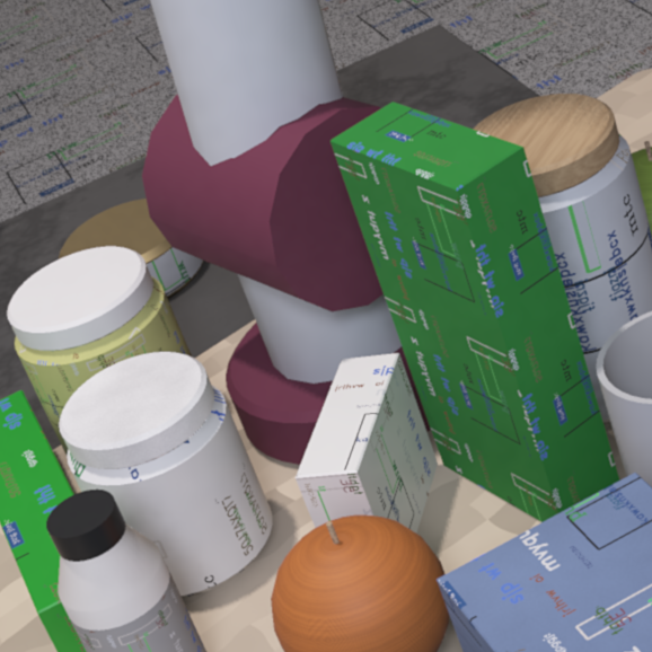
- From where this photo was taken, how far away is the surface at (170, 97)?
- 292.3 cm
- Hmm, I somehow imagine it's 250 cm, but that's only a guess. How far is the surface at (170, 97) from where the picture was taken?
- 292.3 cm
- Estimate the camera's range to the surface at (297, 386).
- 94.4 cm
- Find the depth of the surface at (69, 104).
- 302.4 cm
